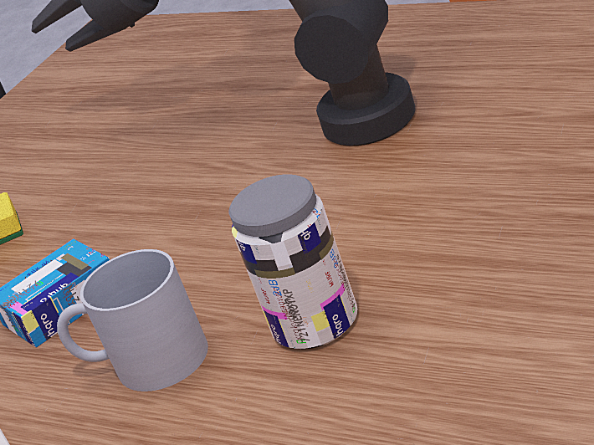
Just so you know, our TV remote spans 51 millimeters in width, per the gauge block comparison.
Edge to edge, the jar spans 81 millimeters.
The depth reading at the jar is 1144 millimeters.
